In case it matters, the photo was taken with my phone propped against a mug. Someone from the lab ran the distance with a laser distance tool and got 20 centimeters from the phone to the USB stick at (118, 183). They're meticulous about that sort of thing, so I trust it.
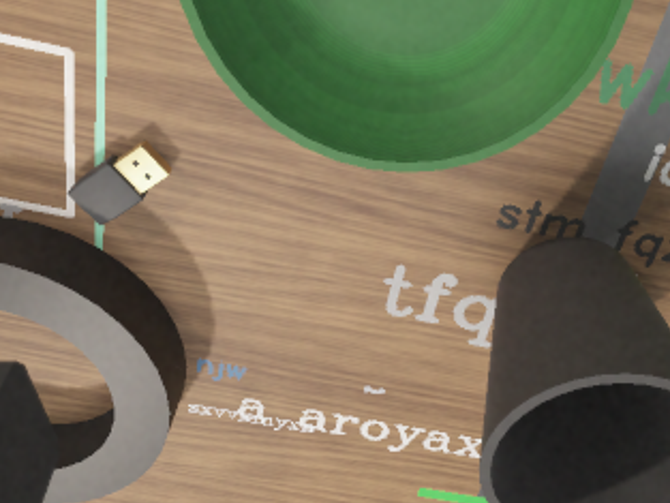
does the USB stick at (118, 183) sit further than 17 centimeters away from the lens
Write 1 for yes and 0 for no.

1

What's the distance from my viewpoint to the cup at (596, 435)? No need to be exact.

20 centimeters

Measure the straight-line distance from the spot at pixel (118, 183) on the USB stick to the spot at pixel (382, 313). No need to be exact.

8 centimeters

